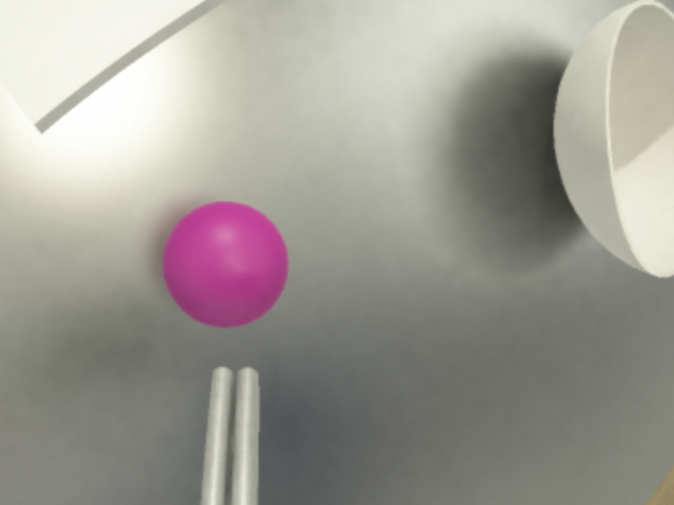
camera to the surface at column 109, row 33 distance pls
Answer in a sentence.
Seen from the camera, the surface at column 109, row 33 lies at a depth of 16.1 cm.
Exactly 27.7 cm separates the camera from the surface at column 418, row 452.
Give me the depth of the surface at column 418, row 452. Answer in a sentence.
Seen from the camera, the surface at column 418, row 452 lies at a depth of 27.7 cm.
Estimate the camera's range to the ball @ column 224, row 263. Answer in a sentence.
The z-distance from the camera to the ball @ column 224, row 263 is 16.3 cm.
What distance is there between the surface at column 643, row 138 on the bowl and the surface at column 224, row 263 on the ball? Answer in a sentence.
A straight line from the surface at column 643, row 138 on the bowl to the surface at column 224, row 263 on the ball would be 32.6 cm long.
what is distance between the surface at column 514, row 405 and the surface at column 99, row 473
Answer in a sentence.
The 3D distance between the surface at column 514, row 405 and the surface at column 99, row 473 comes to 24.9 cm.
